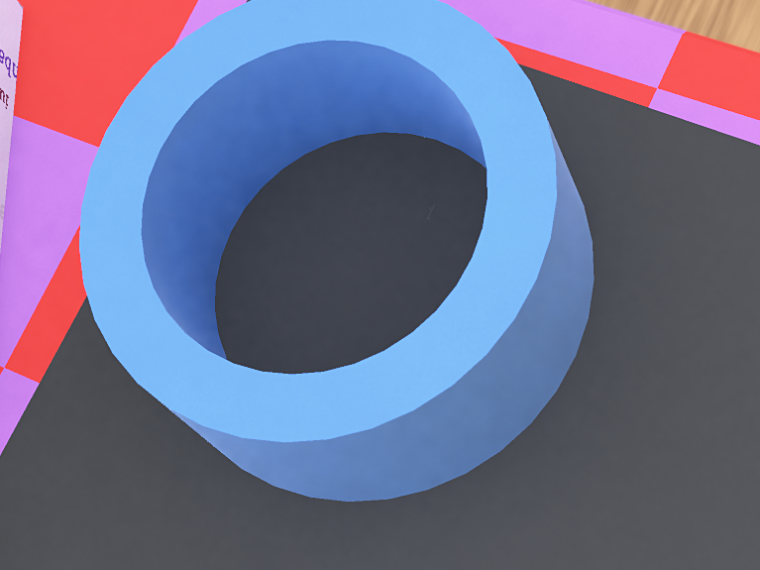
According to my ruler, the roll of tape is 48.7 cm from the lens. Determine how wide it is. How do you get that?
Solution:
Distance: about 48.7 cm (given)
Opposite edges: (149, 71), (547, 401)
Span in pixels = sqrt((547 - 149)^2 + (401 - 71)^2) = 517 px
Focal length: about 1960 px
Physical span = distance * span in pixels / focal length = 48.7 * 517 / 1960 = 12.8 cm
